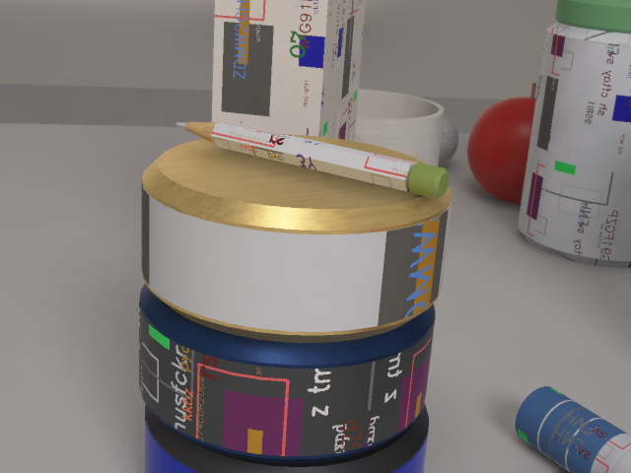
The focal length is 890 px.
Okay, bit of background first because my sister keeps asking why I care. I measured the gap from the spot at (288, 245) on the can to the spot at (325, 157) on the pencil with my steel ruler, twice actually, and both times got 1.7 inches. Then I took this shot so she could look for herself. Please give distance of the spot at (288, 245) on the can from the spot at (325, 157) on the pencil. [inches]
1.7

